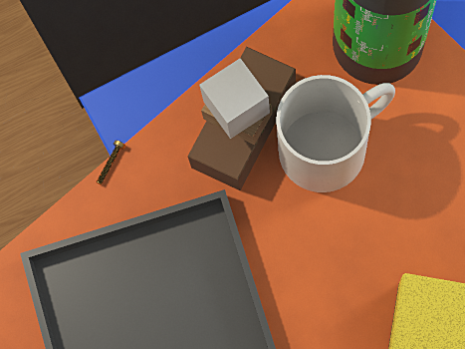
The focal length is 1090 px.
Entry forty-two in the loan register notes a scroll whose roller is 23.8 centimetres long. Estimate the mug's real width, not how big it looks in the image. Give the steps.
Distance ≈ 93.4 cm
Edges: (278, 105), (366, 145)
Size in the image = √((366 - 278)² + (145 - 105)²) = 97 px
True size = distance × size in the image / focal length = 93.4 × 97 / 1090 = 8.3 cm
